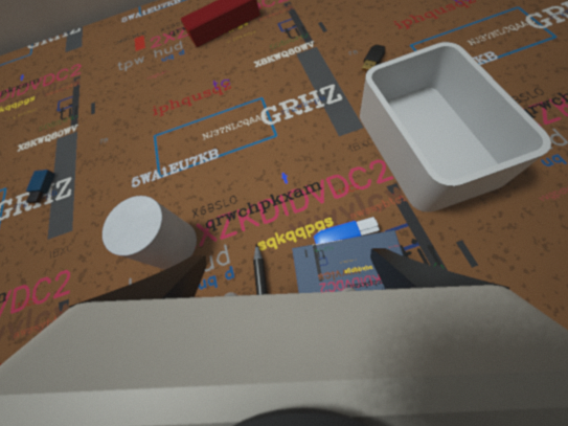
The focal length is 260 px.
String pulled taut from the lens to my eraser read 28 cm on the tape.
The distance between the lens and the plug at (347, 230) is 20.7 cm.
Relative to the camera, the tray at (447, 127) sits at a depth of 23.8 cm.
